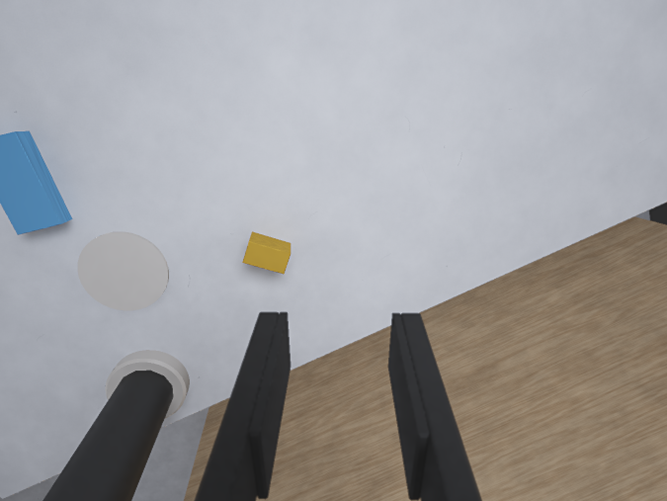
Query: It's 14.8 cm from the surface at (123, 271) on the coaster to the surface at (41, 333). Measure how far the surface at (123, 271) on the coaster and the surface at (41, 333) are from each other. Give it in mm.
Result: 148
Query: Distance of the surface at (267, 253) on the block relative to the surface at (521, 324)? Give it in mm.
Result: 873
